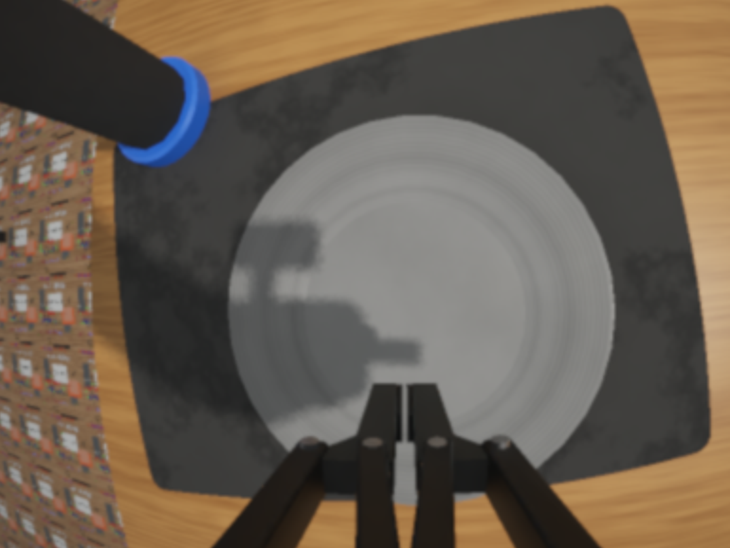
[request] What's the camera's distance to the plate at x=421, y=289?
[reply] 0.278 meters
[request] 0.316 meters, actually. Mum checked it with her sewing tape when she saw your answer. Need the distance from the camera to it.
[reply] 0.316 meters
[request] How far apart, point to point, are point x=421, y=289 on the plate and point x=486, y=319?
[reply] 0.048 meters
